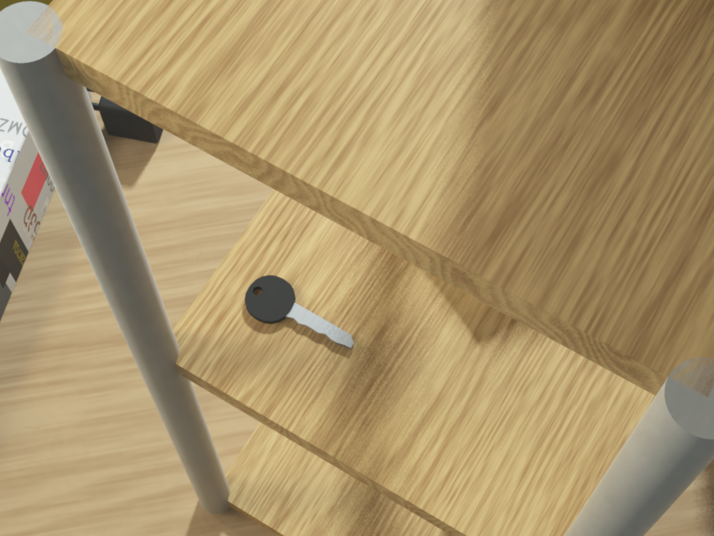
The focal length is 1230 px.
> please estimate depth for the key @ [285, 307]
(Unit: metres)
0.499 m
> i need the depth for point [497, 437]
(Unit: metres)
0.479 m
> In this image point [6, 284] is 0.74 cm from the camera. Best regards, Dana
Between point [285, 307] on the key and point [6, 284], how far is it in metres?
0.303 m
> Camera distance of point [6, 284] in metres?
About 0.741 m, going by the photo. Is 0.74 cm a typo?
